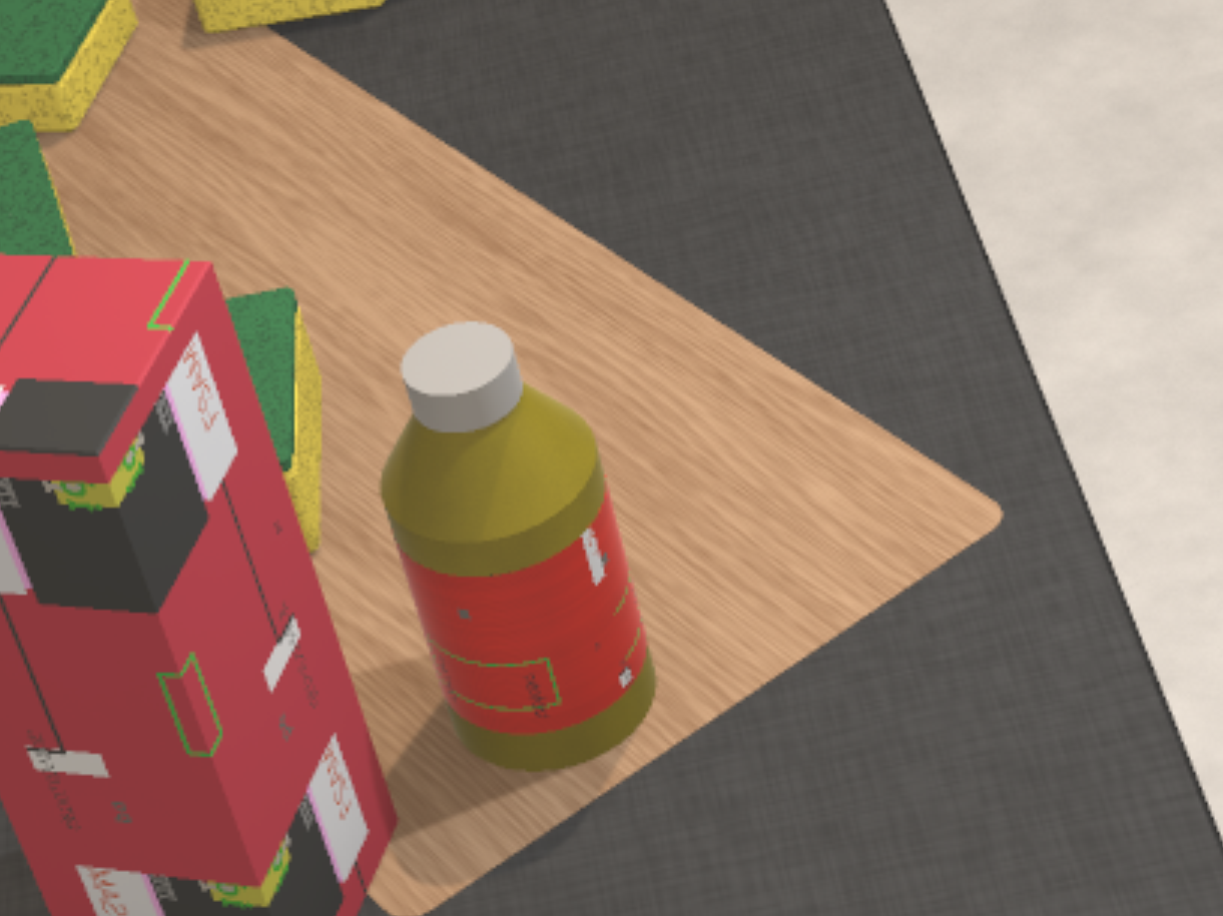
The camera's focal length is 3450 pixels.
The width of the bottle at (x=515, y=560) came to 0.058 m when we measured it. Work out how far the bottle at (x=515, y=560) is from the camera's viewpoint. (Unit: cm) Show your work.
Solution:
Physical size ≈ 5.8 cm, as given
Edges: (407, 575), (615, 515)
Size in pixels = √((615 − 407)² + (575 − 515)²) = 216 px
Depth = focal length × physical size / size in pixels = 3450 × 5.8 / 216 = 92.6 cm
